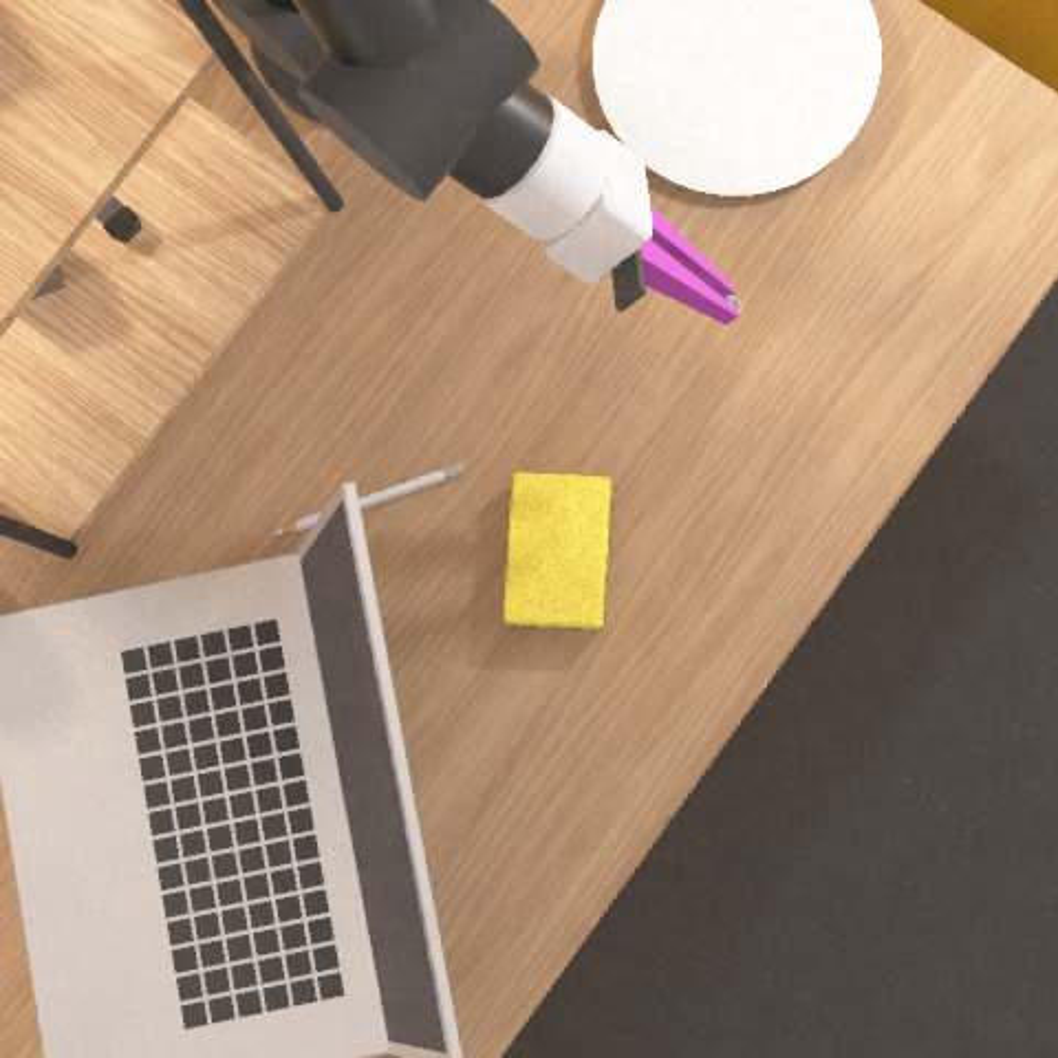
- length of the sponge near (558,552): 0.1 m
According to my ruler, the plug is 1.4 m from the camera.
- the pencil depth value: 1.4 m
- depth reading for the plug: 1.4 m
